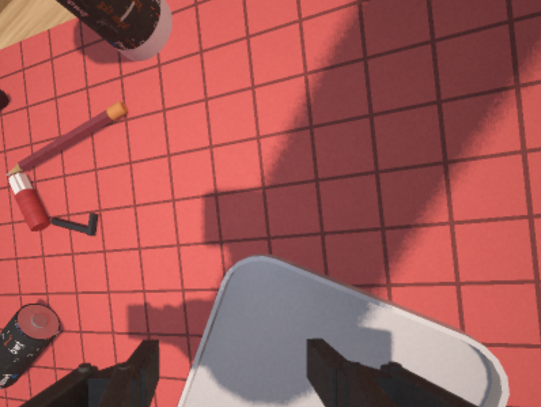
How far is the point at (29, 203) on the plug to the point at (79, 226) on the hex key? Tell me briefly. About 4.4 centimetres apart.
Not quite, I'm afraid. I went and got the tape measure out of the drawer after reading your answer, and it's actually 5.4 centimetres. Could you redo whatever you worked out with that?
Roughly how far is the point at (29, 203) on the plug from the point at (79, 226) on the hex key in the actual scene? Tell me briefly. It comes to 5.4 centimetres.
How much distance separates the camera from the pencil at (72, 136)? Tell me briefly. The depth is 23.6 centimetres.
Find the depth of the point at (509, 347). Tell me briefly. The depth is 20.2 centimetres.
